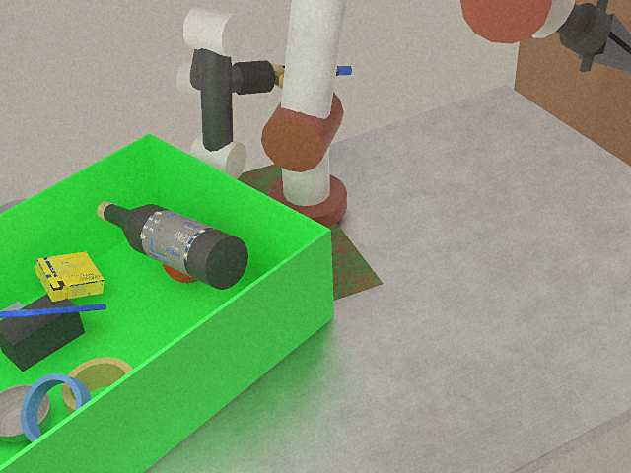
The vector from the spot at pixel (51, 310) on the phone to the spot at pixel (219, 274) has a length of 0.22 m.
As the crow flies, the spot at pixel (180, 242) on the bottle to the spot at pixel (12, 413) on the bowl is 0.33 m.
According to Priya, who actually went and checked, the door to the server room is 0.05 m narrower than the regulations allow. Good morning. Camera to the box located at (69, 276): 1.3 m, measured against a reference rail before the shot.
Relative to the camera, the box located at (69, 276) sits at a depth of 1.3 m.
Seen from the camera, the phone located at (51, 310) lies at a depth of 1.14 m.
